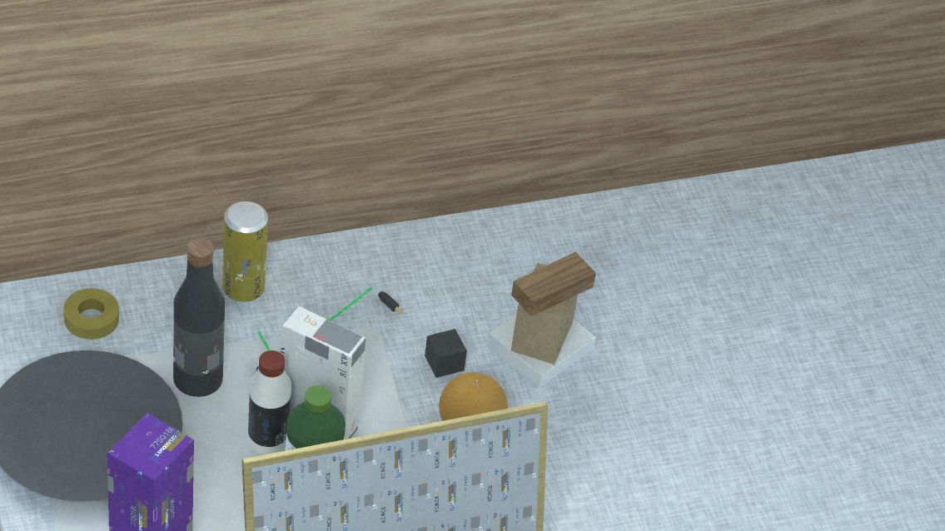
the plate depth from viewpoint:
3.1m.
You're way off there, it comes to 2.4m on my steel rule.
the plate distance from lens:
2.4m.
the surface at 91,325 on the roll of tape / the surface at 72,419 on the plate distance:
0.1m.
